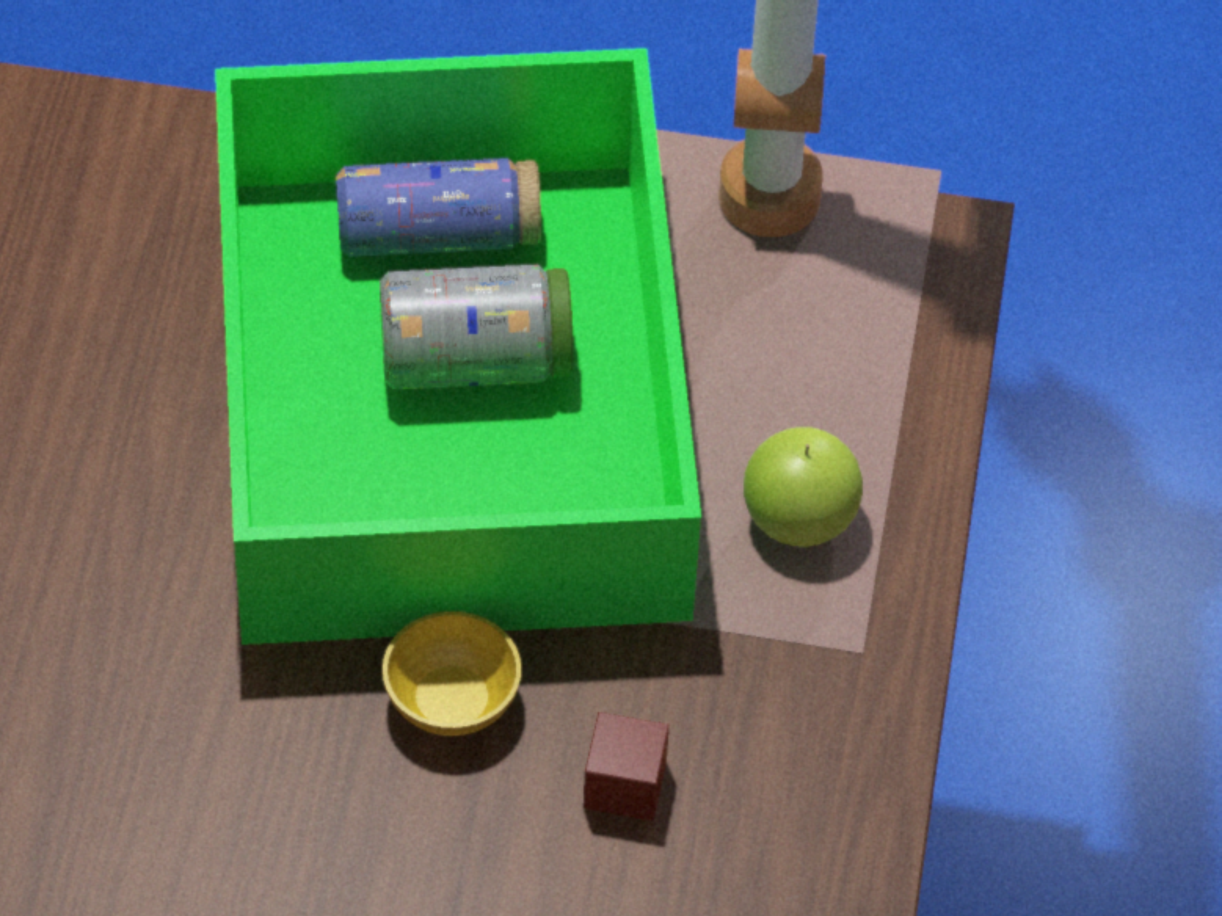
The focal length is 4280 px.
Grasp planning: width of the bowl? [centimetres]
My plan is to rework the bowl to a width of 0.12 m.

9 cm

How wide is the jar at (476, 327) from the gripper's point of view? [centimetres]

8 cm

